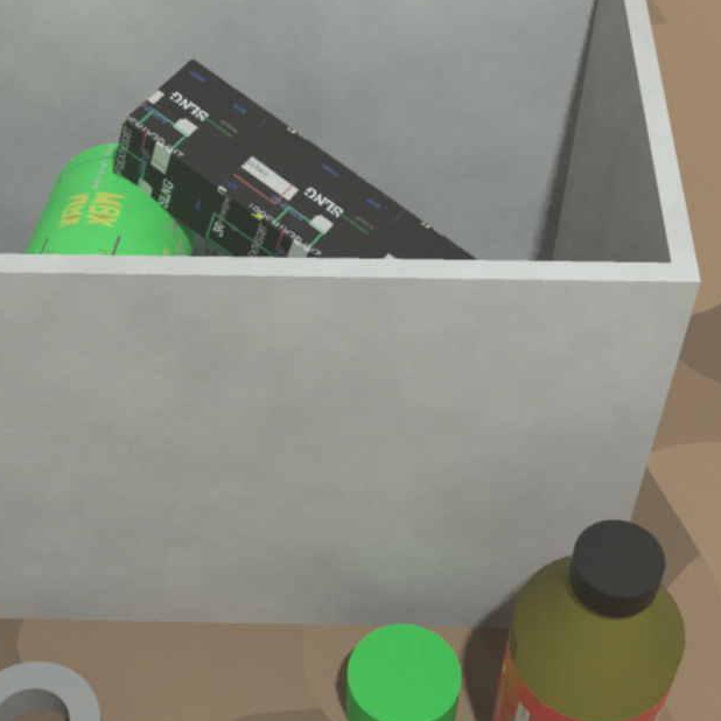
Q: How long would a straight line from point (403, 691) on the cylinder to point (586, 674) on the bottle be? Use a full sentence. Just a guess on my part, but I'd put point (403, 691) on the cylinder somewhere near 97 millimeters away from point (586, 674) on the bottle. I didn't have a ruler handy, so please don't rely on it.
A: As the crow flies, point (403, 691) on the cylinder to point (586, 674) on the bottle is 105 millimeters.
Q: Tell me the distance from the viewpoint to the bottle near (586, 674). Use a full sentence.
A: The distance from the camera to the bottle near (586, 674) is 493 millimeters.
